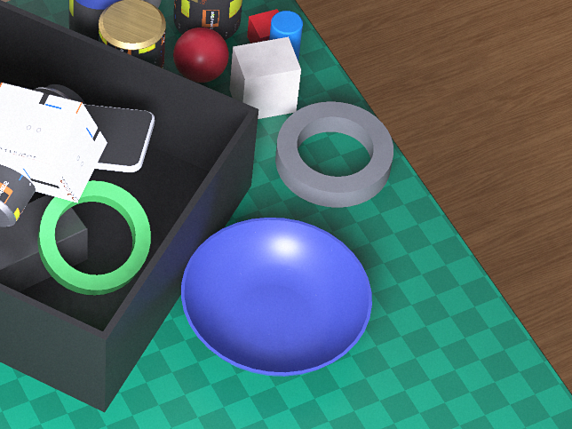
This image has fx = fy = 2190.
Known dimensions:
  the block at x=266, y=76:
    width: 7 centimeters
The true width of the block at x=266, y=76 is 7 centimeters.
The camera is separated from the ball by 213 centimeters.
